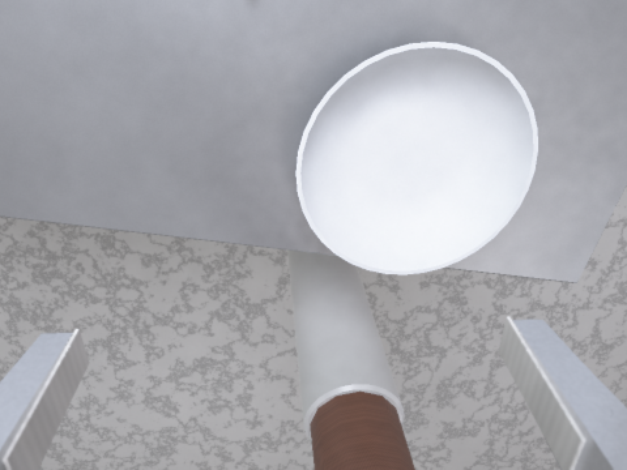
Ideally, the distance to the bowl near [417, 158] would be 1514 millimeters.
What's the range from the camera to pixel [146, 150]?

326 millimeters

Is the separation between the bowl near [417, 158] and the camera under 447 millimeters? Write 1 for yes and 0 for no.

1

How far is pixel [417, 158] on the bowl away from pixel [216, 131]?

138 millimeters

